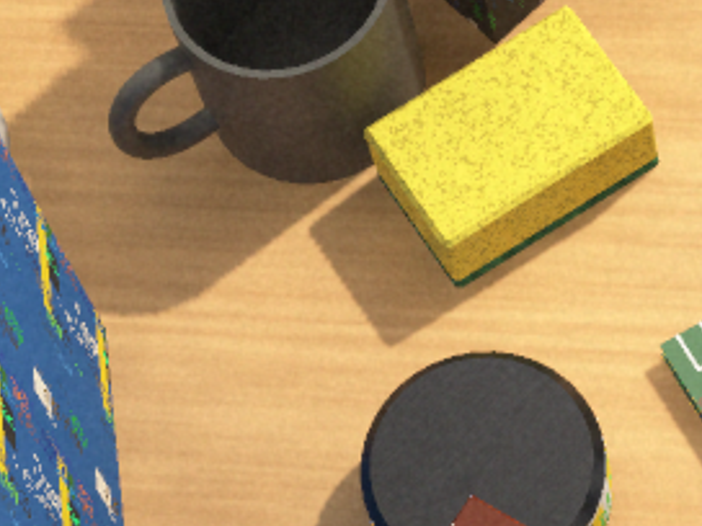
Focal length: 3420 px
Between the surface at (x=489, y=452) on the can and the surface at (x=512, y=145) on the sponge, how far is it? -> Around 11.5 cm.
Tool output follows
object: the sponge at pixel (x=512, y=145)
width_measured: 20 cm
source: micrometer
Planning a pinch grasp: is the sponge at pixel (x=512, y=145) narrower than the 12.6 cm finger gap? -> no
